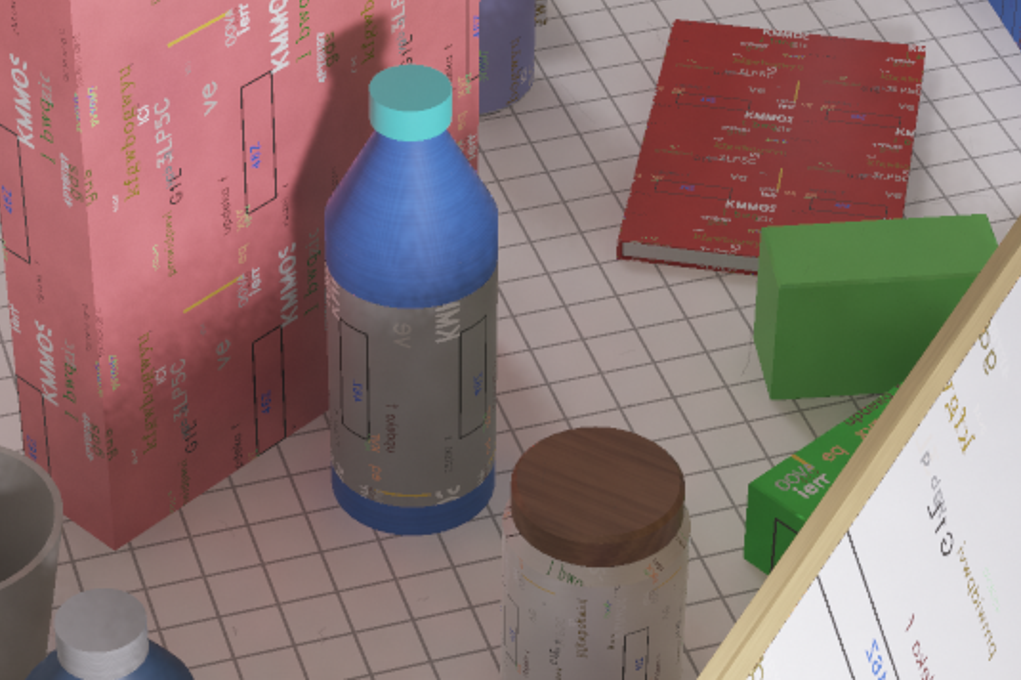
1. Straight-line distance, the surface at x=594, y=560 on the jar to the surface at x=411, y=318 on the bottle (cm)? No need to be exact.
approx. 13 centimeters
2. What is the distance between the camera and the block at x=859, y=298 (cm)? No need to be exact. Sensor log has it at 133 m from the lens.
Roughly 133 centimeters. The 133 m figure must have the wrong number or unit.
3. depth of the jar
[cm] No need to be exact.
approx. 115 centimeters
